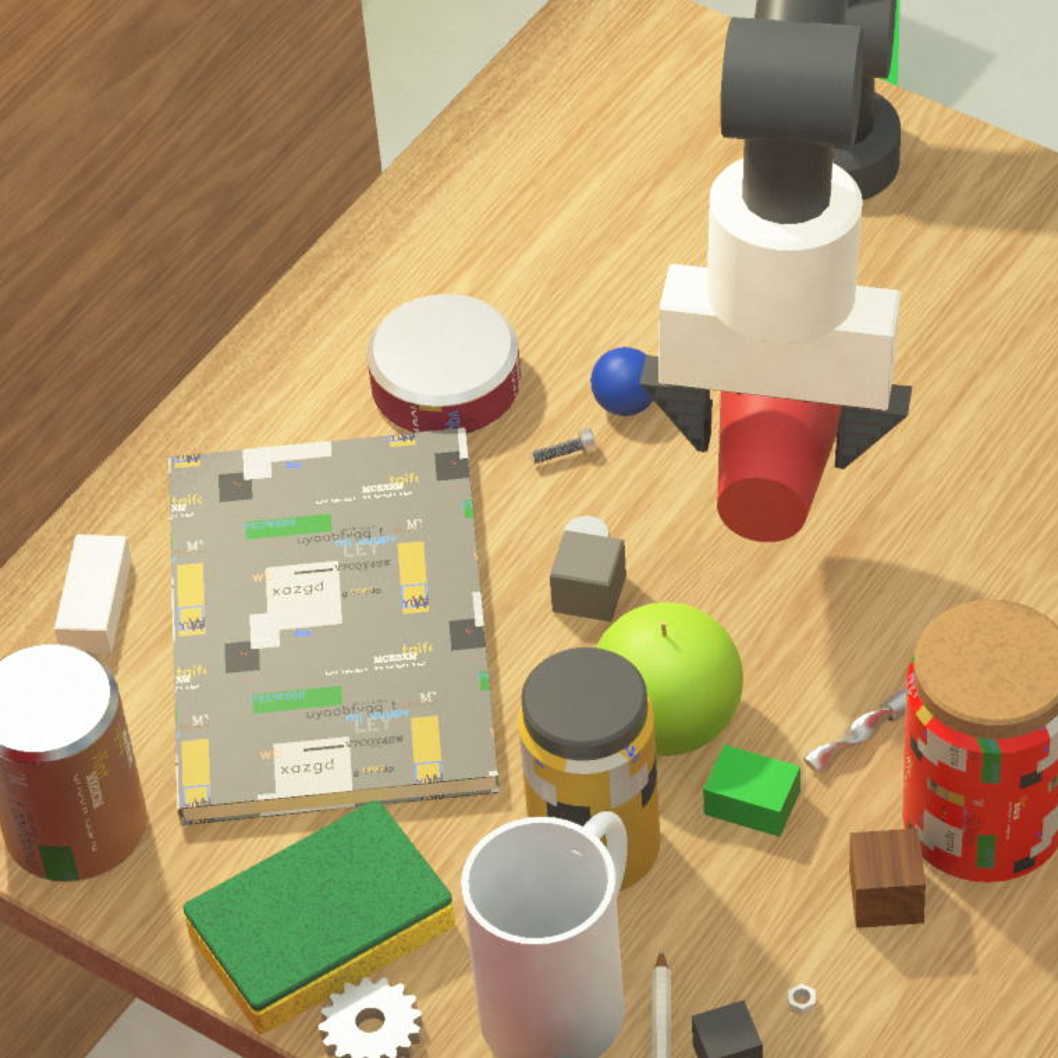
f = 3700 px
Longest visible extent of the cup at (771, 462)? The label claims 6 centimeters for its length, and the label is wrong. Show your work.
Depth ≈ 191.6 cm
Edges: (764, 542), (781, 398)
Span in pixels = √((781 - 764)² + (542 - 398)²) = 145 px
Real span = depth · span in pixels / focal length = 191.6 · 145 / 3700 = 7.5 cm
